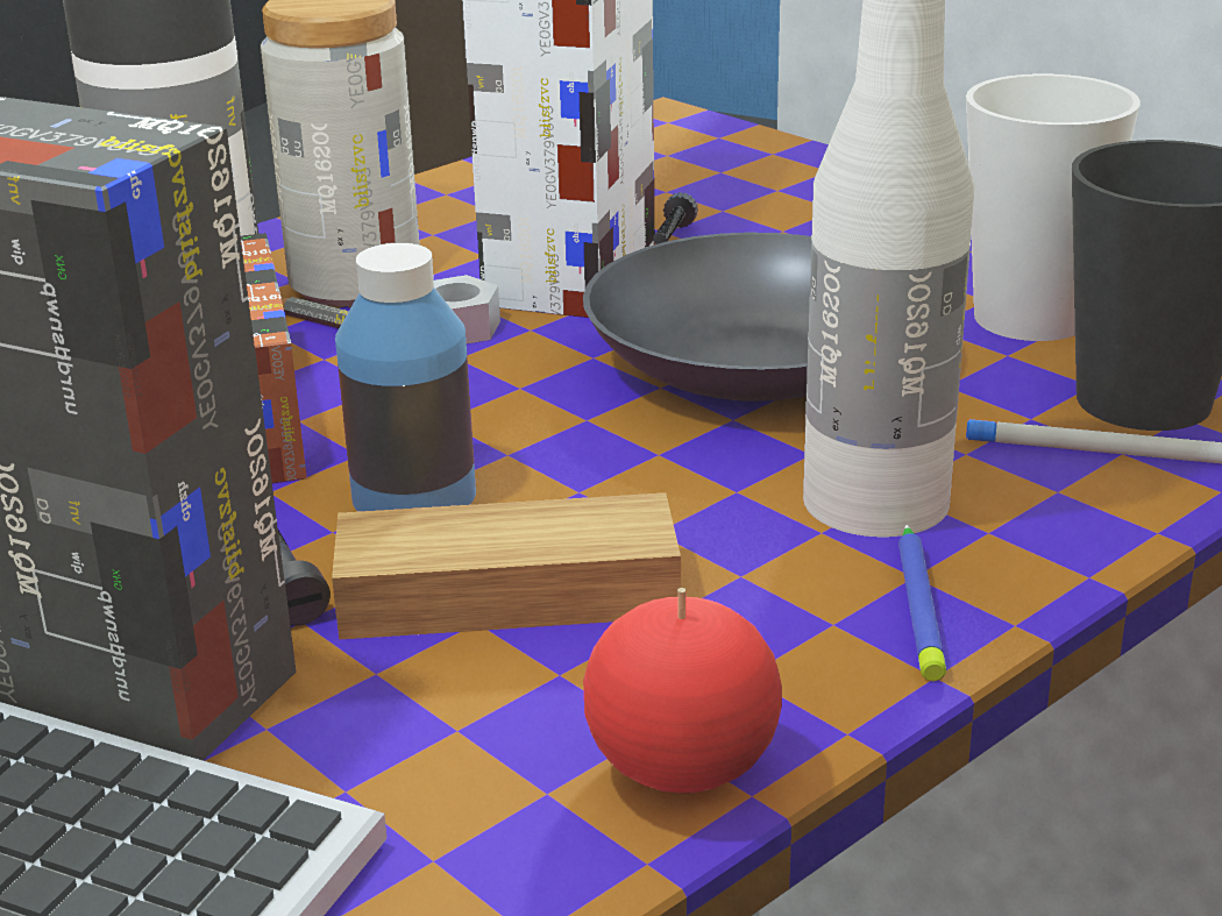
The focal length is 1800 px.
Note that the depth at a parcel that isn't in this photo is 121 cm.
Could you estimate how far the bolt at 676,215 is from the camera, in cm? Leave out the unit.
101
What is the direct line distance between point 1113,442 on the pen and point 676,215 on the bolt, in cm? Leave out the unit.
32
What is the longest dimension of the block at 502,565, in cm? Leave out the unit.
13
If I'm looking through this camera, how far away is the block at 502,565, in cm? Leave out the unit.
66
